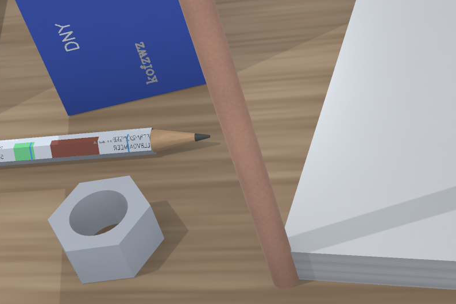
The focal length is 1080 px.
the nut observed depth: 378 mm
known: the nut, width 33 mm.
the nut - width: 33 mm
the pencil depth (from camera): 420 mm
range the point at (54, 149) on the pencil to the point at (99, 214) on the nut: 45 mm
